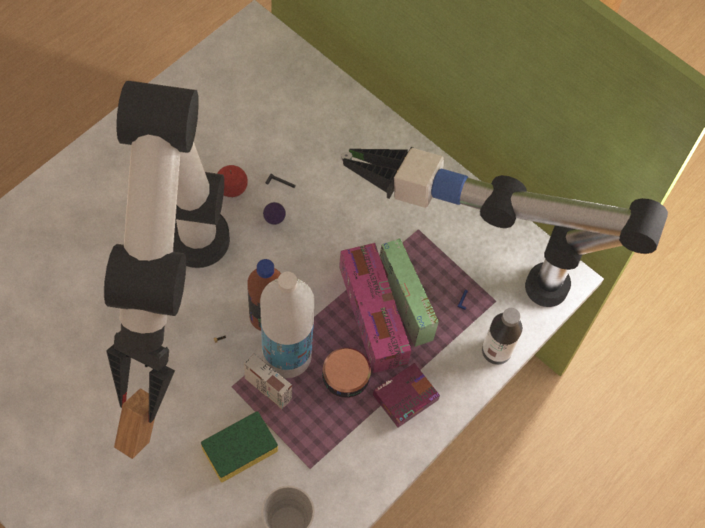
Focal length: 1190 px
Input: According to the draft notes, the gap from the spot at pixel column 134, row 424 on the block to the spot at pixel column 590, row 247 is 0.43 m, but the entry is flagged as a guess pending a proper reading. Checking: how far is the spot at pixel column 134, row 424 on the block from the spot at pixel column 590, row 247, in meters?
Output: 0.8 m
